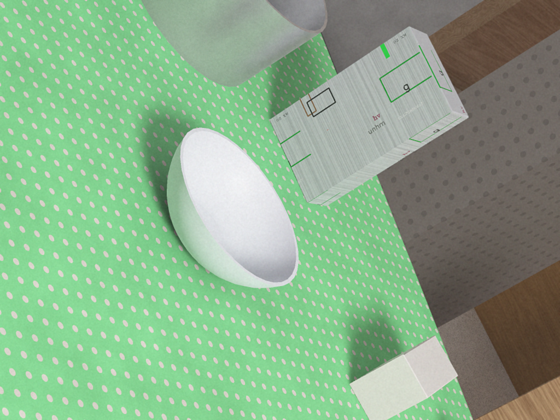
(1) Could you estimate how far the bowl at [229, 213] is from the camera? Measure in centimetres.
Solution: 112
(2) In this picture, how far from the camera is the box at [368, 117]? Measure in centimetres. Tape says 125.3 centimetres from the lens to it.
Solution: 125.3
